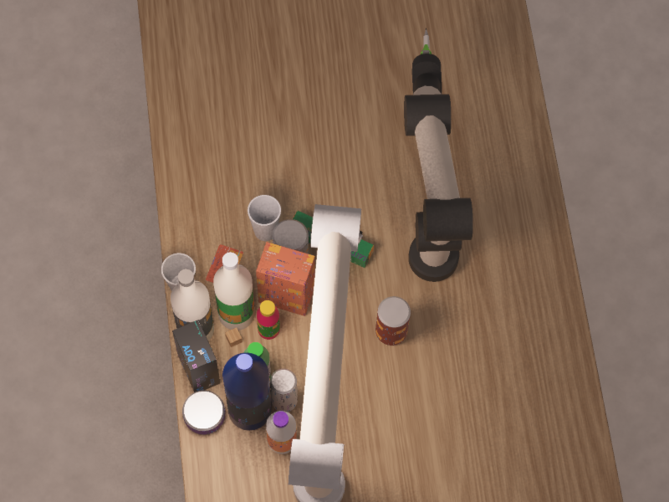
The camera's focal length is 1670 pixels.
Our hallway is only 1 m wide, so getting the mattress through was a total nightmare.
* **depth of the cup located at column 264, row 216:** 3.52 m
